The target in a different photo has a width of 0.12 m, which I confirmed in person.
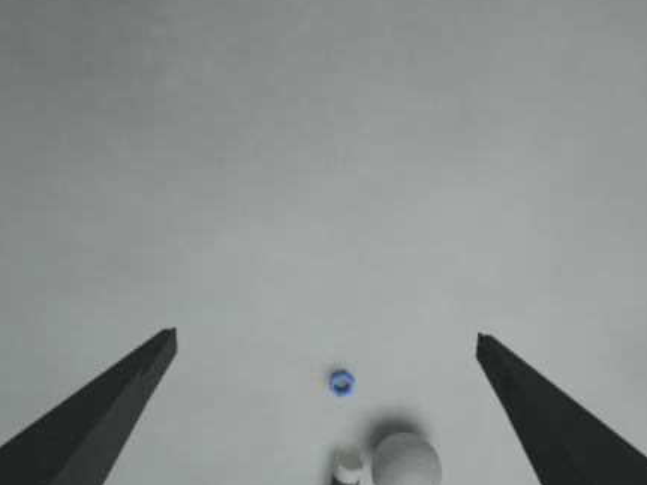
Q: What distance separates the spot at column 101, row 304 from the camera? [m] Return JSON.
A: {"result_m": 0.285}
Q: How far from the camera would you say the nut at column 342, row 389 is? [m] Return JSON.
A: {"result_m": 0.299}
